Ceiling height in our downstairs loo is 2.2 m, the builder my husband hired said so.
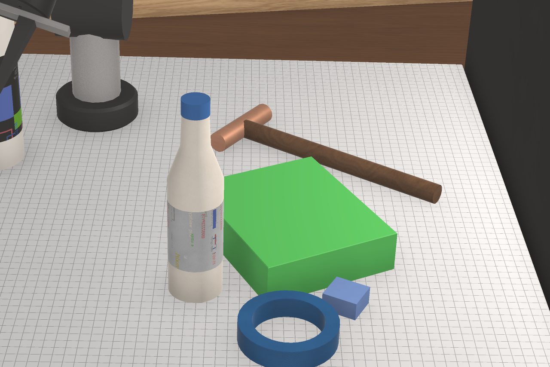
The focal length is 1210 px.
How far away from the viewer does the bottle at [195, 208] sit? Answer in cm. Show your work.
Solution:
Actual span ≈ 5.9 cm
Endpoints: (167, 197), (223, 197)
Span in the image = 223 - 167 = 56 px
Distance from the camera = focal length · actual span / span in the image = 1210 · 5.9 / 56 = 127.5 cm
